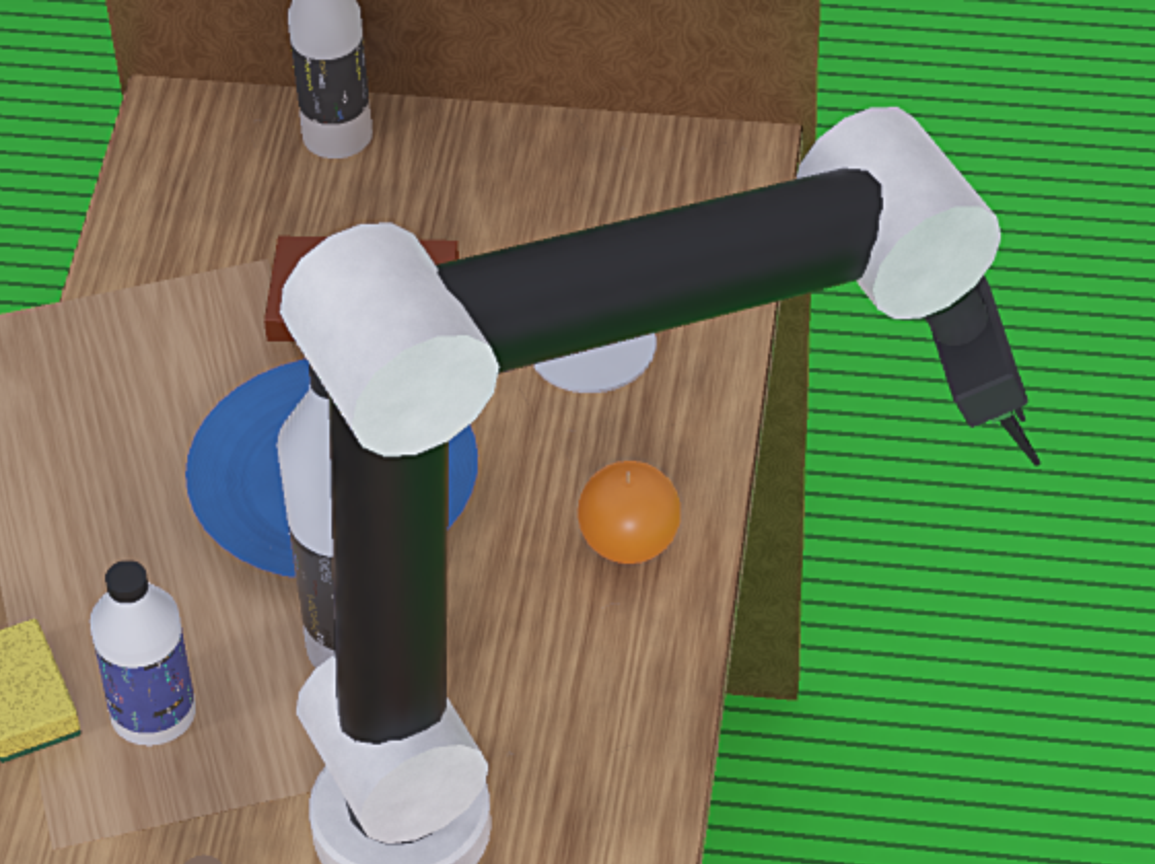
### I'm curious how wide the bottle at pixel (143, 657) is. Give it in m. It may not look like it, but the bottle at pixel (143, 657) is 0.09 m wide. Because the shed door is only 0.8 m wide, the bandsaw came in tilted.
0.09 m

